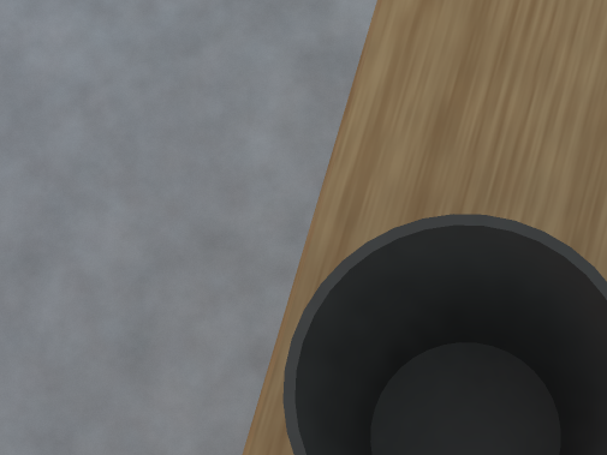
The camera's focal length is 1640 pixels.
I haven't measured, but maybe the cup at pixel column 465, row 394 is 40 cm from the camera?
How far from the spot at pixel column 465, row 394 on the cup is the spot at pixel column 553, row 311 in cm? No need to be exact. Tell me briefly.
Approximately 6 cm.

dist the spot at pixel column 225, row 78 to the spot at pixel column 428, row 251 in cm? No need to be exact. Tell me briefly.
Somewhere around 92 cm.

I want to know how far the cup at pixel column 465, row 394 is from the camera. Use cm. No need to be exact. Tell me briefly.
50 cm.

